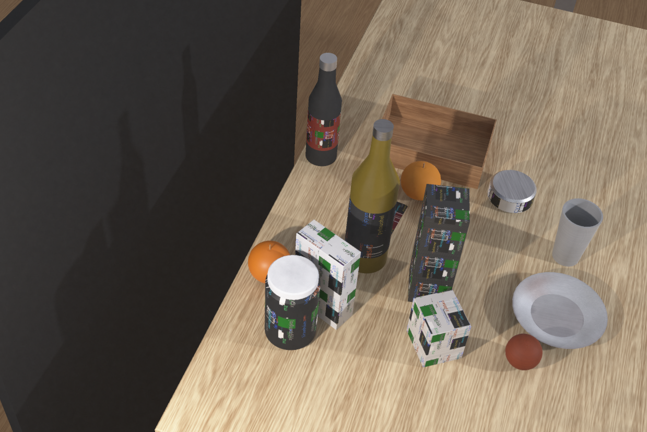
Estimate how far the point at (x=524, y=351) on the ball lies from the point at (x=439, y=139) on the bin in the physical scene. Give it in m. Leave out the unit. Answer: 0.53
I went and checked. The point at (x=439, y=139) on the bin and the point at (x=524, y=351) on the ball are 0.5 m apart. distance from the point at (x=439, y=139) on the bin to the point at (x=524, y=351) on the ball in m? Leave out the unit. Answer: 0.5
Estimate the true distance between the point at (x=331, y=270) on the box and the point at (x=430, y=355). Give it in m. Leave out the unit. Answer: 0.19
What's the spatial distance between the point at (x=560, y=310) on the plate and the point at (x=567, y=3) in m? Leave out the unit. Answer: 1.97
